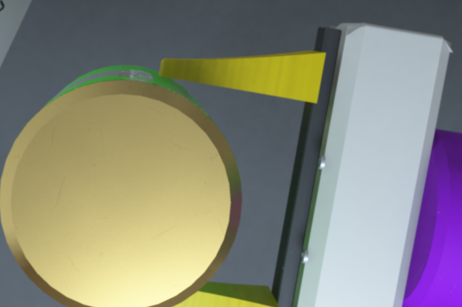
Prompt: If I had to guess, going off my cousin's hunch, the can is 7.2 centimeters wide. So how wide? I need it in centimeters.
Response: 7.3 centimeters.

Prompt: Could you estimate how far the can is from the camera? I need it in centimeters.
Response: 26.7 centimeters.

